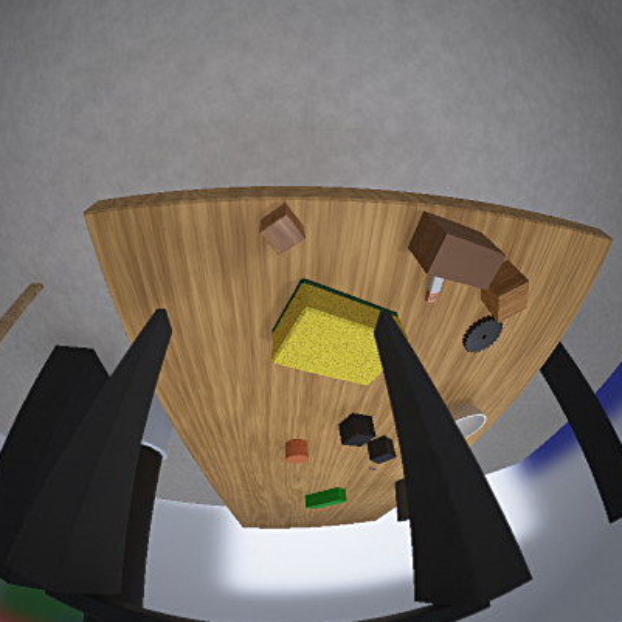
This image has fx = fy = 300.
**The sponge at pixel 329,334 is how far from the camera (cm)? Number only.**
22.2

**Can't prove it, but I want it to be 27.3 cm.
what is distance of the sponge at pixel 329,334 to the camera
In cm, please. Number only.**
22.2

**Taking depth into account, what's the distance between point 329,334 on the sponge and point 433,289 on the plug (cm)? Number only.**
9.8

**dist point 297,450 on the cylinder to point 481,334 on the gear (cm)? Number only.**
28.8

